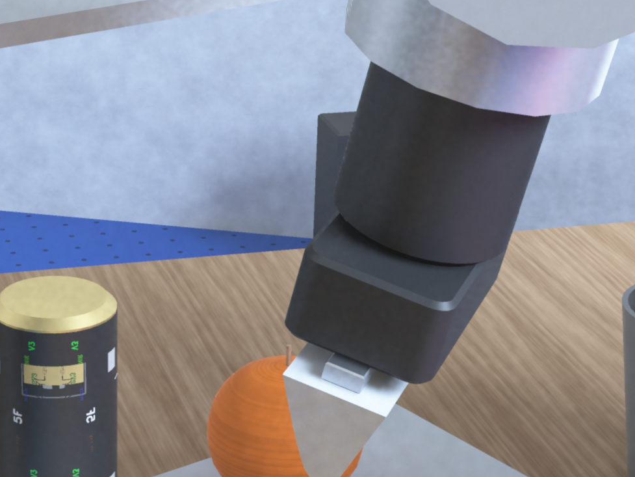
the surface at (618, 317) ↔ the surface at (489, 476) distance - 24.1 centimeters
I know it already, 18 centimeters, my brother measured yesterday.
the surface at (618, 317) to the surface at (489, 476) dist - 18 centimeters
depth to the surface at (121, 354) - 85.5 centimeters
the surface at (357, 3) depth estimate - 41.8 centimeters
